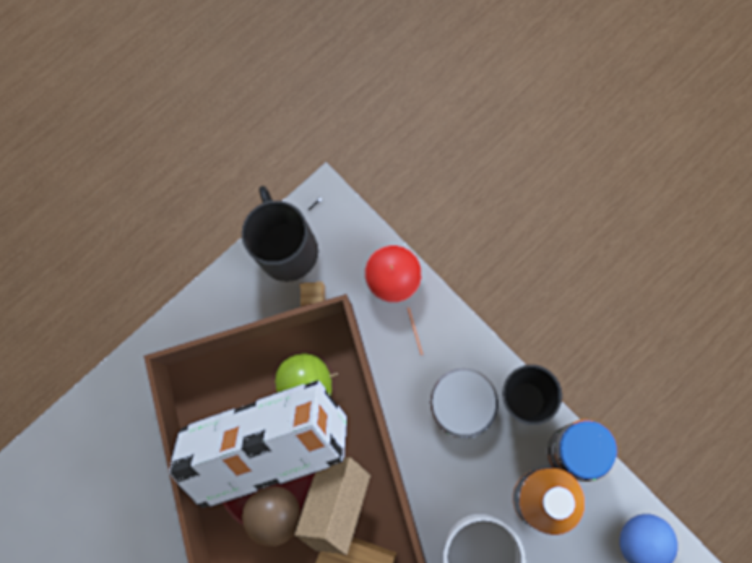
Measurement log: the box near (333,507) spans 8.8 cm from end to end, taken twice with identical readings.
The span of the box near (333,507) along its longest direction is 8.8 cm.
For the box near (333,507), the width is 5 cm.
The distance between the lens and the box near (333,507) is 85.9 cm.
